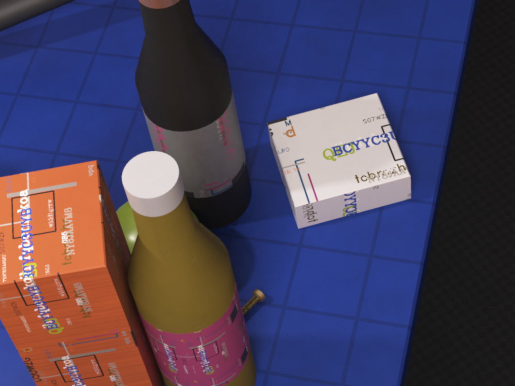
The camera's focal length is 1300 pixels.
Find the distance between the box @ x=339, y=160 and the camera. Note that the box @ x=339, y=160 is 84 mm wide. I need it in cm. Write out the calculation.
Real size = 8.4 cm (given)
Edges: (281, 176), (397, 144)
Size in the image = √((397 - 281)² + (176 - 144)²) = 120 px
Distance = focal length × real size / size in the image = 1300 × 8.4 / 120 = 91.0 cm
